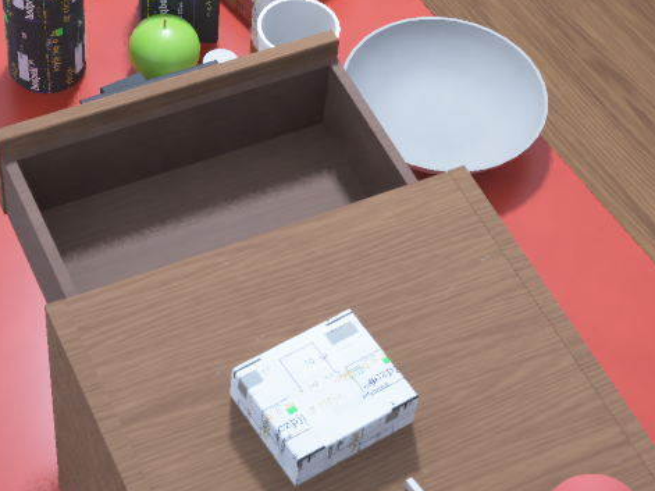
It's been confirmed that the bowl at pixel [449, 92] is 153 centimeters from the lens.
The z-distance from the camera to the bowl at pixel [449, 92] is 153 centimeters.
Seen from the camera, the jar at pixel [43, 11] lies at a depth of 140 centimeters.
